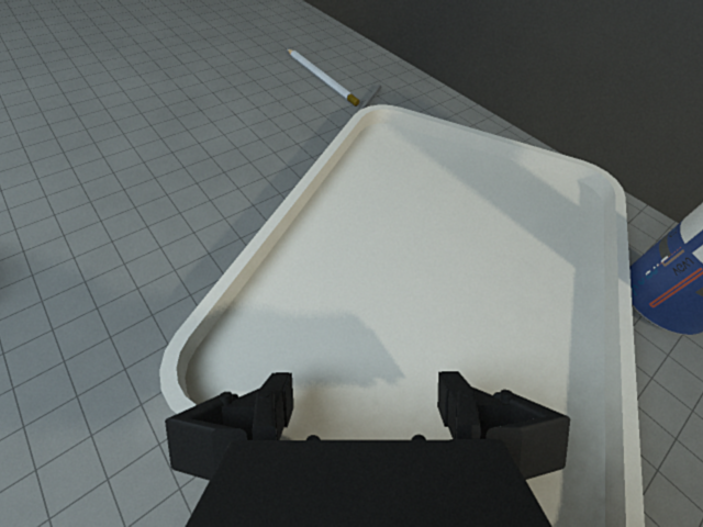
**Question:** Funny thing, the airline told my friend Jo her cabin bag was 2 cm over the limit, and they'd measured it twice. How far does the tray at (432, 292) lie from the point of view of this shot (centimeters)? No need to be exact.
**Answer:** Approximately 22 cm.

